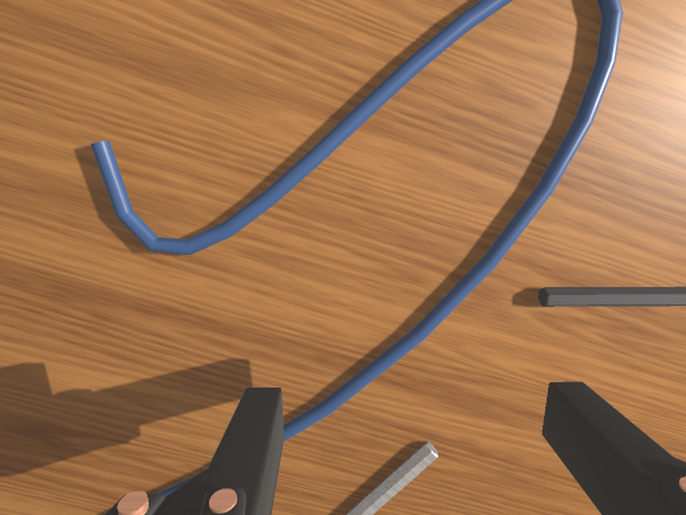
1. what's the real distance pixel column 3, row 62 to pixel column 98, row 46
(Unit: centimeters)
3.3
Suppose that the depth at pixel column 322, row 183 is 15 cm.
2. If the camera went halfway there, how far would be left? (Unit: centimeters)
7.5
